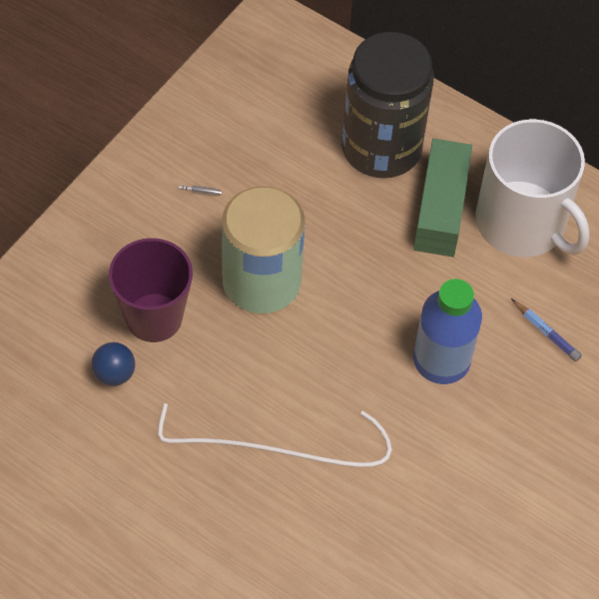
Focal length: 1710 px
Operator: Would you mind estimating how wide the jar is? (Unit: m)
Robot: It's about 0.08 m across.
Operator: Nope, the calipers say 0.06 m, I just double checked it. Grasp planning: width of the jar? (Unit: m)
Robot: Based on your figure, 0.06 m.
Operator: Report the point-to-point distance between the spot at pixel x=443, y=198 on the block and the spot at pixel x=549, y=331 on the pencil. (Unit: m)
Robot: It comes to 0.12 m.
